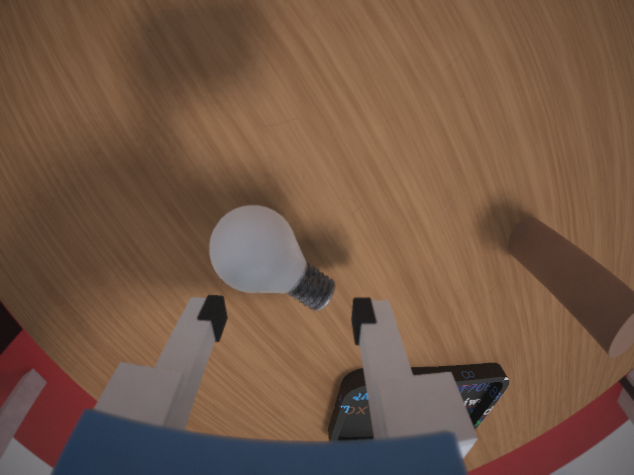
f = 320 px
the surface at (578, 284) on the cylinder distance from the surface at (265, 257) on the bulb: 5 in.
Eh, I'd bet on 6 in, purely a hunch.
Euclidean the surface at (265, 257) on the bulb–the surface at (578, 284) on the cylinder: 5 in.
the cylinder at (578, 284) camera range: 4 in.
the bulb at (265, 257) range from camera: 4 in.
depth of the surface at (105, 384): 8 in.
